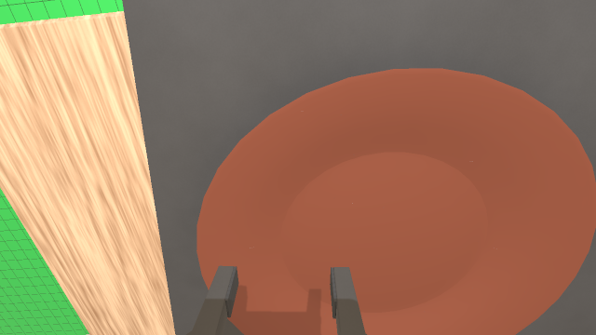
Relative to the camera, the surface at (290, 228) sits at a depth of 217 mm.
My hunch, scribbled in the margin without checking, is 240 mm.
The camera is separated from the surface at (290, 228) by 217 mm.
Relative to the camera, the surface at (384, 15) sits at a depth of 160 mm.
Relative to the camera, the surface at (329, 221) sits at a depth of 214 mm.
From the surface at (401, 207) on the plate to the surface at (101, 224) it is 206 mm.
